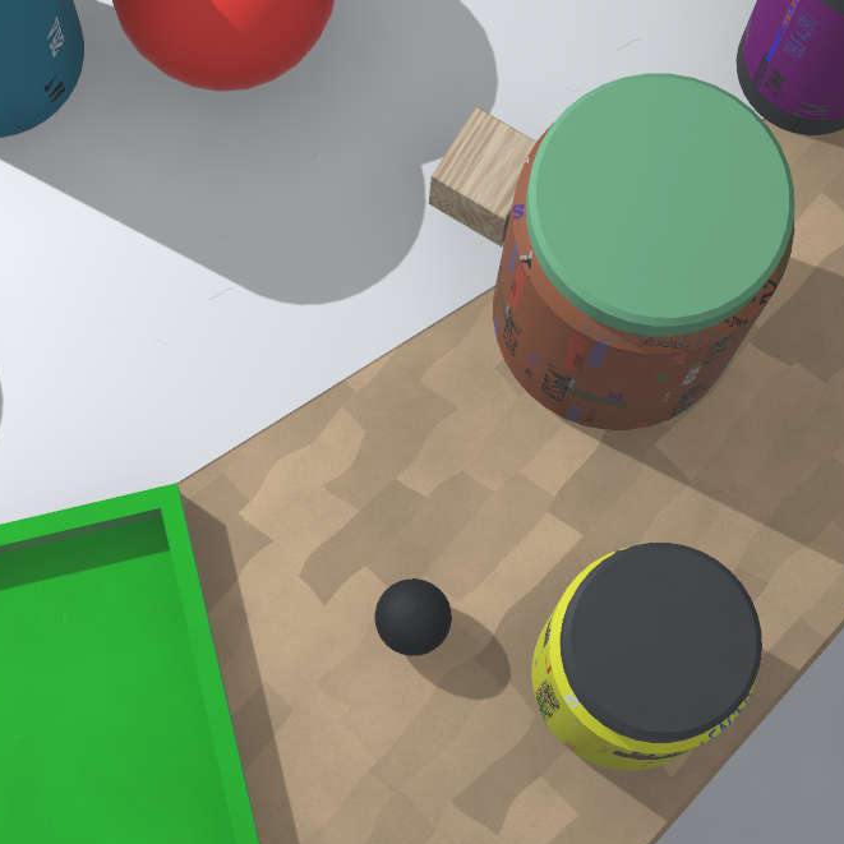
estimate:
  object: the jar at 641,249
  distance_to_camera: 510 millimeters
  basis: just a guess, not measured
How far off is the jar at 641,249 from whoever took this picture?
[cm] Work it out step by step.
Physical span ≈ 8.4 cm
Edge pixels: (520, 174), (752, 324)
Apparent span = √((752 - 520)² + (324 - 174)²) = 276 px
Focal length ≈ 2170 px
Distance from the camera = focal length × physical span / apparent span = 2170 × 8.4 / 276 = 66.0 cm
